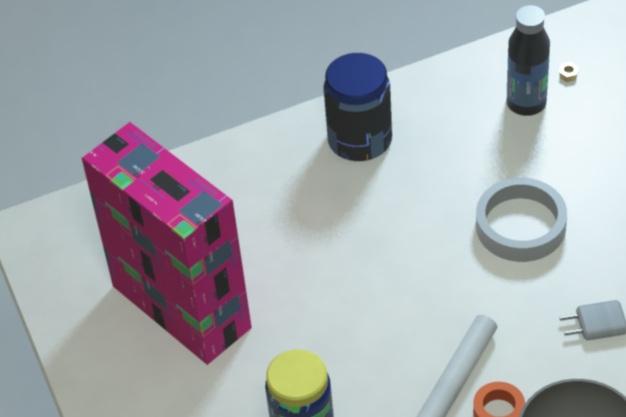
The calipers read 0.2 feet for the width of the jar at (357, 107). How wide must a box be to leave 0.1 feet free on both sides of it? 0.4 feet.
